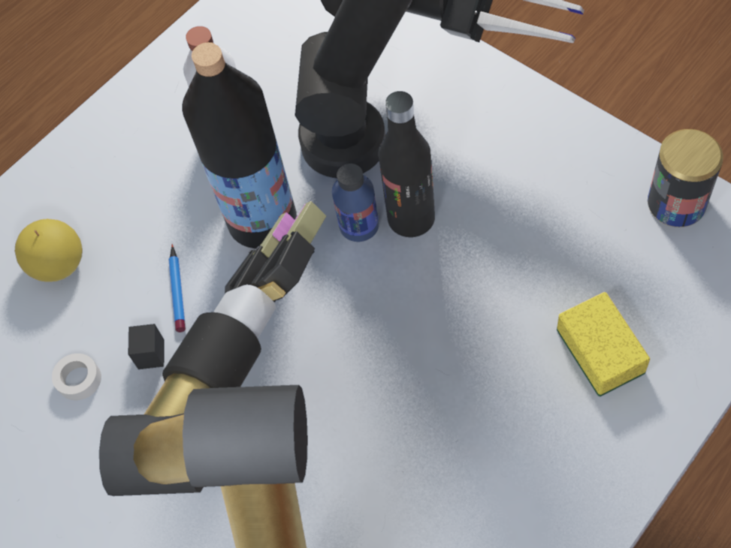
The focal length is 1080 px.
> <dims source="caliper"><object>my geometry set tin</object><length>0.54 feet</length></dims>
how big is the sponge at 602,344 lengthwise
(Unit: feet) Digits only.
0.3
